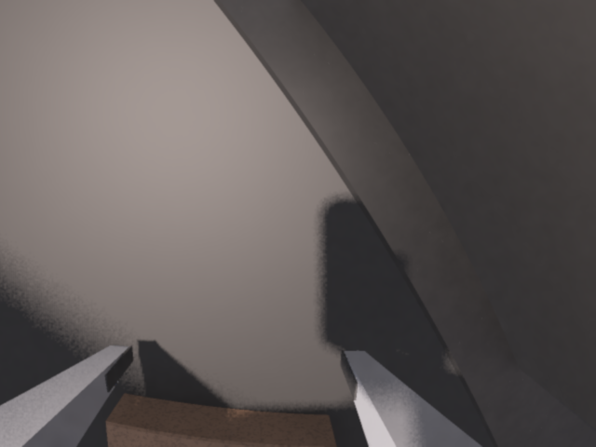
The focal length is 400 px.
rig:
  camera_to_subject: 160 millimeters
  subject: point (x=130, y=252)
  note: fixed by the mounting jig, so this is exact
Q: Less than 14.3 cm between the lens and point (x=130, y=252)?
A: No.
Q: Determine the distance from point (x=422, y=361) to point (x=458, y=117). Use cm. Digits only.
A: 88.9
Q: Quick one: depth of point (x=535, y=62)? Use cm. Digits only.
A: 55.7
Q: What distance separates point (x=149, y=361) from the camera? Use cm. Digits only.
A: 16.5
